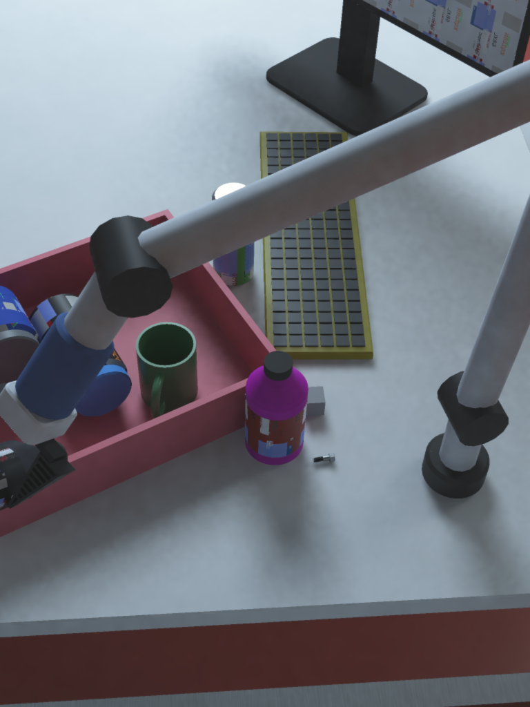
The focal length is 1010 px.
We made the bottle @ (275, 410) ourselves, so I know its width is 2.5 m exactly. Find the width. About 2.5 in, going by the photo. Is 2.5 m a typo?
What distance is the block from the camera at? about 45.5 in
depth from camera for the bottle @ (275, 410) about 41.4 in
